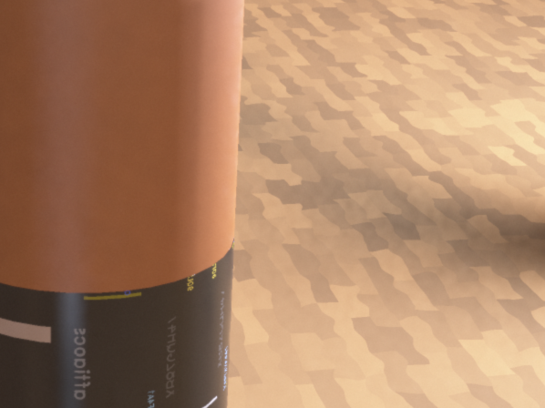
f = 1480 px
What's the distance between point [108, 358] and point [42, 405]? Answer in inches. 0.9 inches
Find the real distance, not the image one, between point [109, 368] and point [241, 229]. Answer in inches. 17.5 inches
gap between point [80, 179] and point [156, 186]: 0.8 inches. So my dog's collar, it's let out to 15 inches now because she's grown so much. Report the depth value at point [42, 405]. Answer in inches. 15.9 inches
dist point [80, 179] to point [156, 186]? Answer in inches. 0.8 inches
